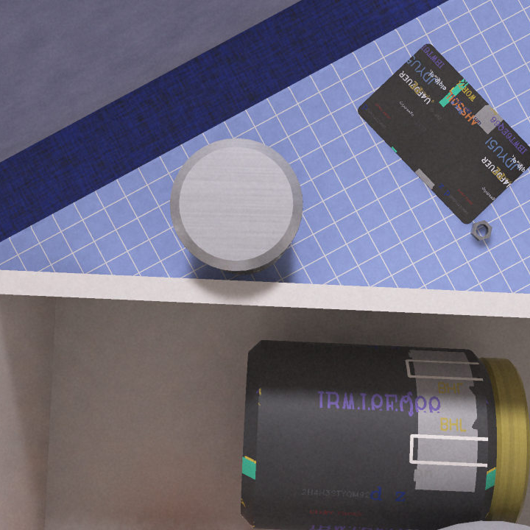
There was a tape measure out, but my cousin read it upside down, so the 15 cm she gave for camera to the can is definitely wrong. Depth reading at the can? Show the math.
Real size ≈ 5.2 cm
Endpoints: (177, 175), (295, 234)
Size in pixels = sqrt((295 - 177)^2 + (234 - 175)^2) = 132 px
Focal length ≈ 950 px
Distance = focal length * real size / size in pixels = 950 * 5.2 / 132 = 37.4 cm
